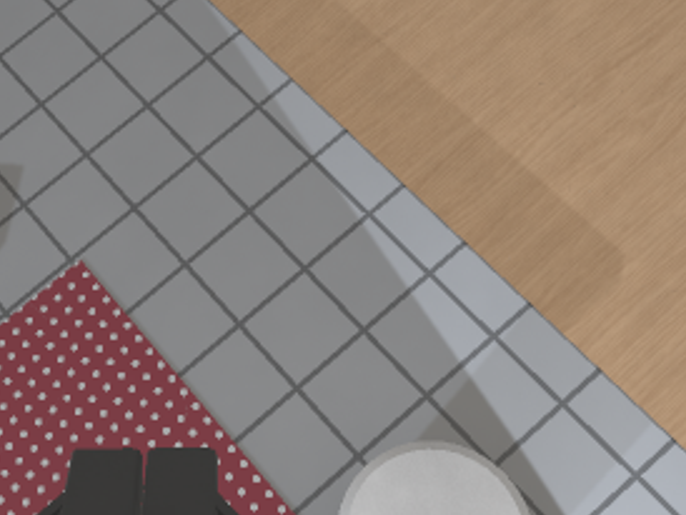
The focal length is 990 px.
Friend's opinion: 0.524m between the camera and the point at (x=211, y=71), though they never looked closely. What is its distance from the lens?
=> ~0.582m
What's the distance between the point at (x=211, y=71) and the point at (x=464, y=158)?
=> ~0.926m
